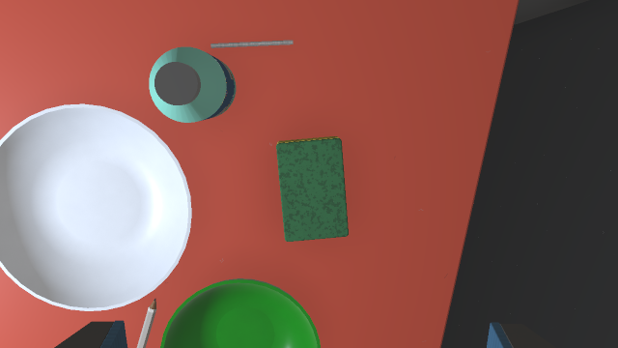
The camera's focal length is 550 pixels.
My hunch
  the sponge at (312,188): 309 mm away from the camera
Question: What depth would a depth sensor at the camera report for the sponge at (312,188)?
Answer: About 489 mm

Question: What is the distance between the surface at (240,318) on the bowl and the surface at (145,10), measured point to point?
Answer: About 303 mm

